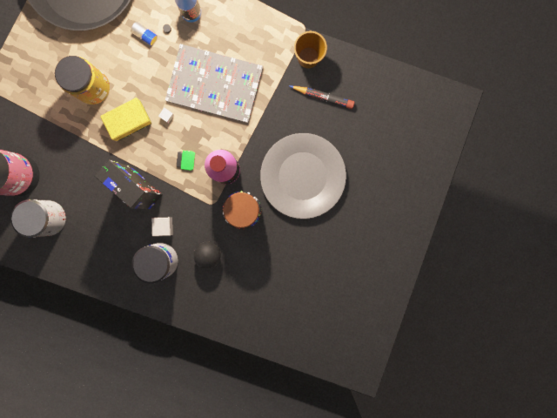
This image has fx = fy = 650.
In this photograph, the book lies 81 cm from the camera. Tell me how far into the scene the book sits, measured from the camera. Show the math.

Distance from the camera = 81.0 cm (given)
Answer: 81.0 cm
